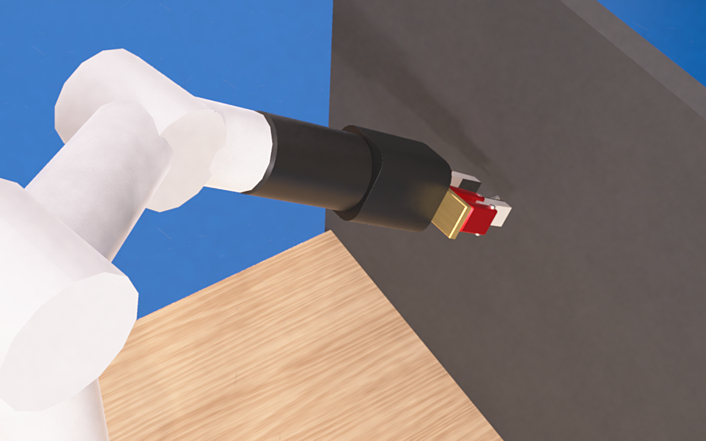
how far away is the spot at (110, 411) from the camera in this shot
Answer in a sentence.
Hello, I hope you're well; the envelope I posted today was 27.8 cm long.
It's about 96 cm away.
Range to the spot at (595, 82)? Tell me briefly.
Depth: 64 cm.
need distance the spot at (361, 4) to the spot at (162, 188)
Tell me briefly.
37.5 cm or so.
